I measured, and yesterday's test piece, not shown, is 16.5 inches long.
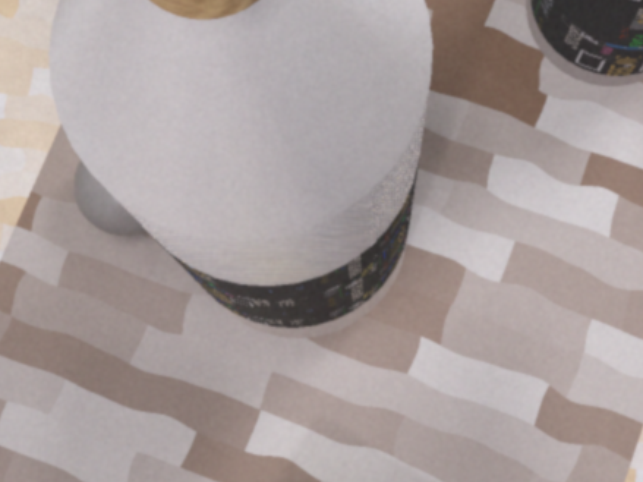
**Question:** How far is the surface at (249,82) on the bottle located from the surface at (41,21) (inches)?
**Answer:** 12.6 inches.

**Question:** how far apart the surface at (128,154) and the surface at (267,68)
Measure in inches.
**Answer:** 1.7 inches.

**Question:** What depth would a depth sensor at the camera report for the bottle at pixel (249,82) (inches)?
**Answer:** 9.8 inches.

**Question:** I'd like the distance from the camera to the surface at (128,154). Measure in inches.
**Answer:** 10.9 inches.

